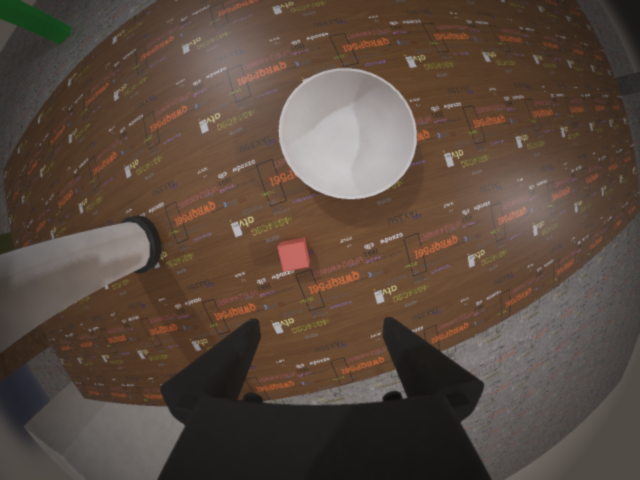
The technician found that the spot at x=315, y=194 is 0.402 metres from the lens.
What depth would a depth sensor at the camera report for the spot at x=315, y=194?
0.402 metres.
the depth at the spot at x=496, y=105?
Approximately 0.364 metres.
